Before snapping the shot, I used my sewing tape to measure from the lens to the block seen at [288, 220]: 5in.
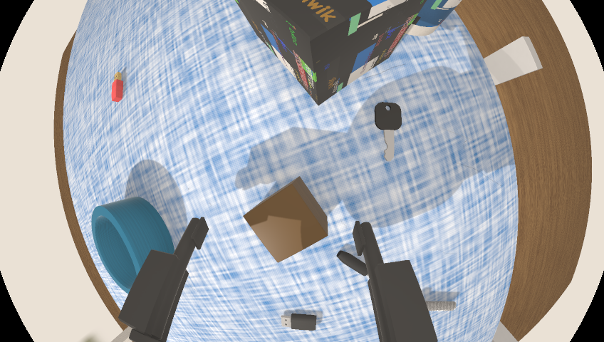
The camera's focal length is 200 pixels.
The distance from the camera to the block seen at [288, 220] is 5in.
